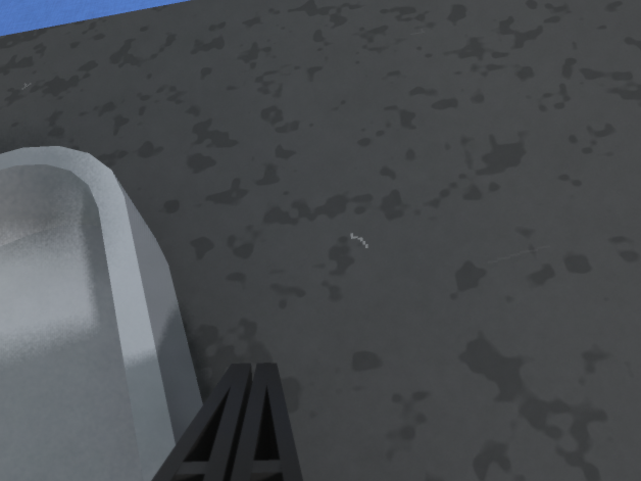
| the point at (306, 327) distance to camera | 153 millimeters. |
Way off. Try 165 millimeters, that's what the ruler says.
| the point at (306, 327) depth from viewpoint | 165 millimeters. |
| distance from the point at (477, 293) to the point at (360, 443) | 48 millimeters. |
